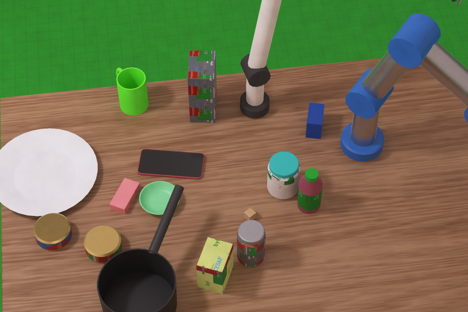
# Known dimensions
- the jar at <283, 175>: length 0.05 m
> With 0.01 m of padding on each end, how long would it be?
0.07 m.
